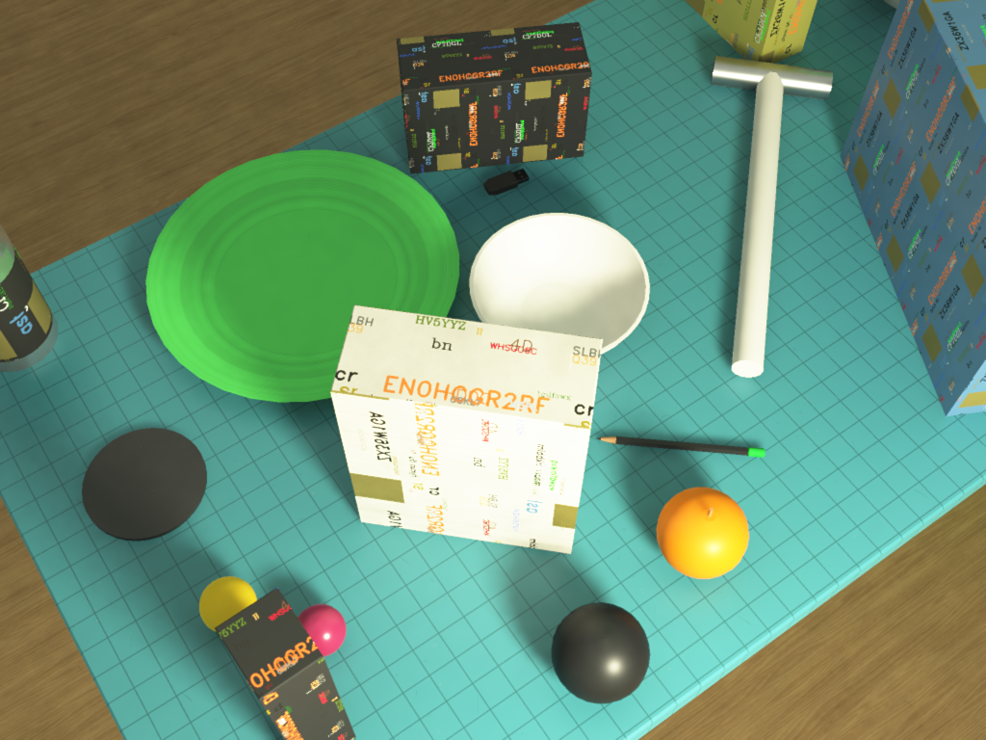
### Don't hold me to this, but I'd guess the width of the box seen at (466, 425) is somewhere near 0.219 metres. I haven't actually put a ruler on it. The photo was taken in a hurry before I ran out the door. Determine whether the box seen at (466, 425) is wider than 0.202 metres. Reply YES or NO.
NO

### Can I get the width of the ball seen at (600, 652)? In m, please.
0.065 metres

